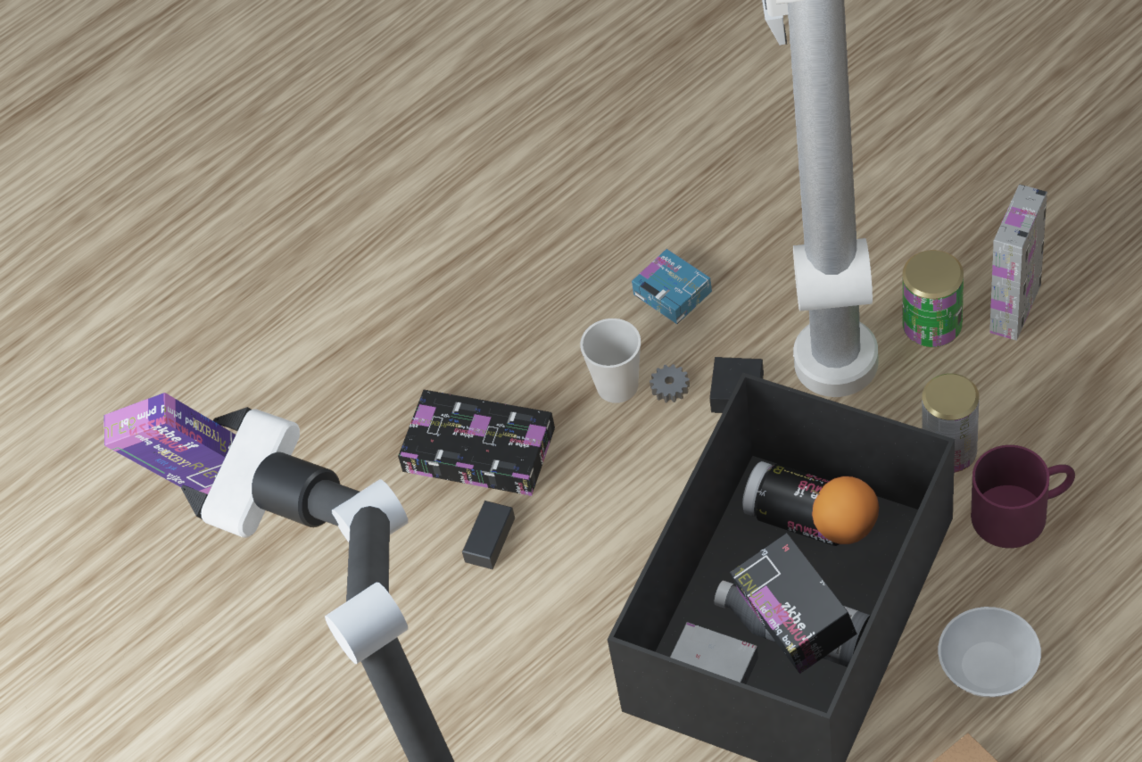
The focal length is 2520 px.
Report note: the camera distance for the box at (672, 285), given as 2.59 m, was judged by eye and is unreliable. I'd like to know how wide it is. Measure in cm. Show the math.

Depth ≈ 320.3 cm
Endpoints: (645, 267), (698, 304)
Size in the image = √((698 − 645)² + (304 − 267)²) = 65 px
Real size = depth × size in the image ÷ focal length = 320.3 × 65 ÷ 2520 = 8.3 cm
